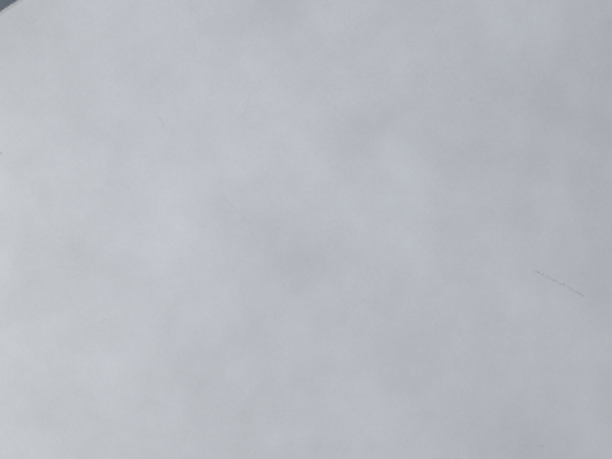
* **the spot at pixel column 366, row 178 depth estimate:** 27.1cm
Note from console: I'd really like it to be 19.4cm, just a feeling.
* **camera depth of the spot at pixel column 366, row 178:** 27.1cm
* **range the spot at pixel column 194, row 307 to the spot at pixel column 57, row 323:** 5.7cm
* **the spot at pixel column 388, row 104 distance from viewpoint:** 27cm
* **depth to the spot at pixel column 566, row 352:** 28.8cm
